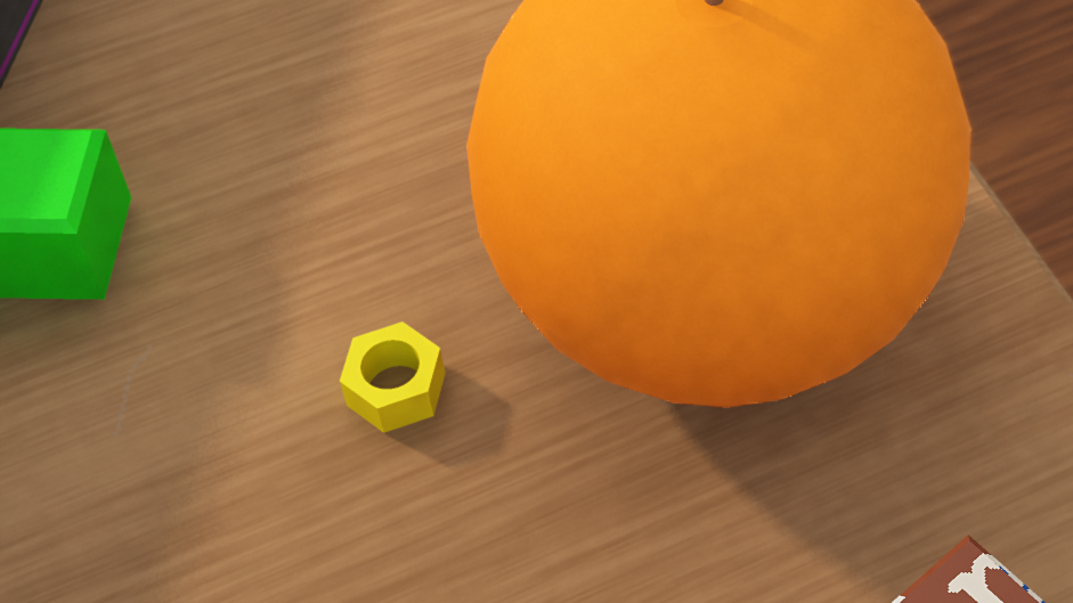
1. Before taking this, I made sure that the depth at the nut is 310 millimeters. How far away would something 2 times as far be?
That comes to 620 millimeters.
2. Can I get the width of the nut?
14 millimeters
